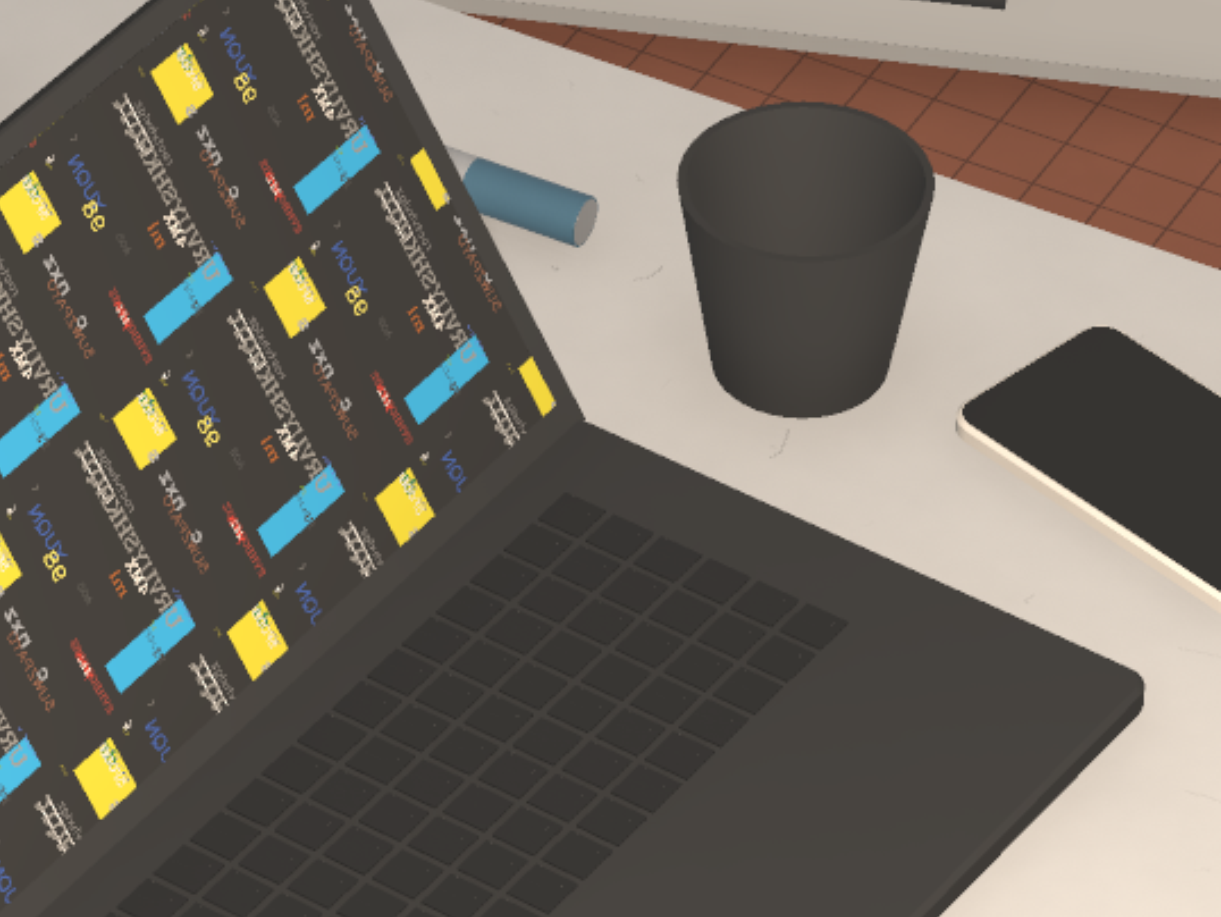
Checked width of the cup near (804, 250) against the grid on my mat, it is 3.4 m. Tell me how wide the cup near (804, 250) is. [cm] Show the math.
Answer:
3.4 m can't be right, so I'll go by the picture.
Distance from the camera: about 296.1 cm
Edge pixels: (693, 259), (915, 259)
Apparent size = 915 - 693 = 222 px
Focal length: about 9010 px
Physical size = distance from the camera * apparent size / focal length = 296.1 * 222 / 9010 = 7.3 cm
